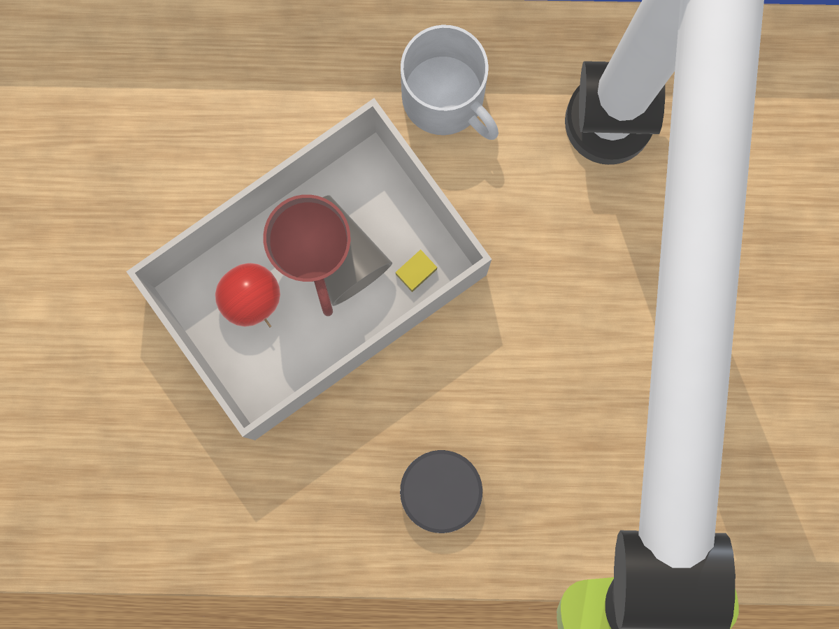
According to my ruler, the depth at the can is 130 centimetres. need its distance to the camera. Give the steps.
Distance = 130.0 cm (as stated)
There's nothing to calculate: the depth is 130.0 cm.
